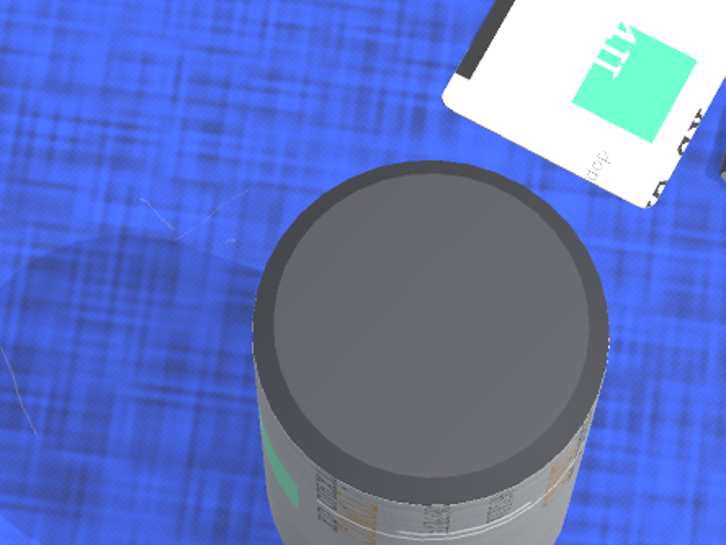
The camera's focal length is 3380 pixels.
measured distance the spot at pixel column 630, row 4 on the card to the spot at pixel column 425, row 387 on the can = 0.179 m
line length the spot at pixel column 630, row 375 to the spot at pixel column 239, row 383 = 0.086 m
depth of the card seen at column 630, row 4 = 0.769 m
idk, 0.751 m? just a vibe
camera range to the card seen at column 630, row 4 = 0.769 m
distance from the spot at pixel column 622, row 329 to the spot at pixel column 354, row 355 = 0.141 m
